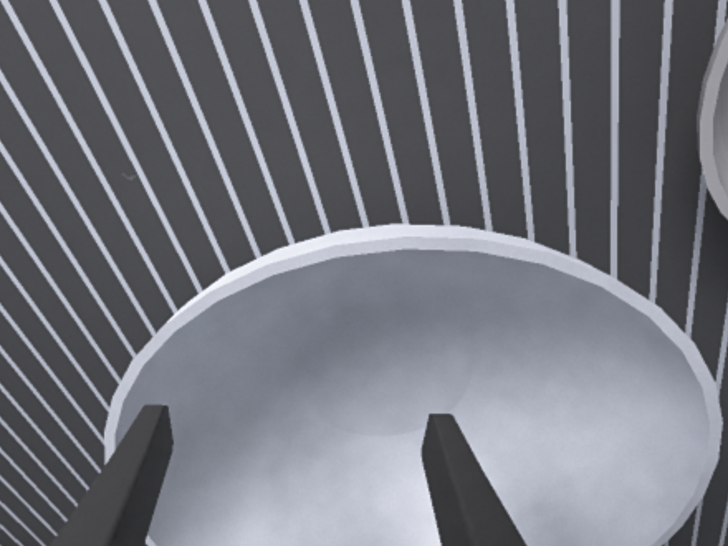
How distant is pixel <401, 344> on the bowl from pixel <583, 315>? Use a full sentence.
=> Going straight from pixel <401, 344> on the bowl to pixel <583, 315> covers 64 millimetres.
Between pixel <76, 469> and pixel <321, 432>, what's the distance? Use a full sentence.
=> The distance from pixel <76, 469> to pixel <321, 432> is 127 millimetres.
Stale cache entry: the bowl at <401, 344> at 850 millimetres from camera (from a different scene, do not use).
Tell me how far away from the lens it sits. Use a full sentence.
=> The z-distance from the camera to the bowl at <401, 344> is 186 millimetres.
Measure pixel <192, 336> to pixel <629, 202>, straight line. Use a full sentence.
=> A straight line from pixel <192, 336> to pixel <629, 202> would be 148 millimetres long.
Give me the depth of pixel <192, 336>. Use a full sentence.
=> Relative to the camera, pixel <192, 336> sits at a depth of 144 millimetres.
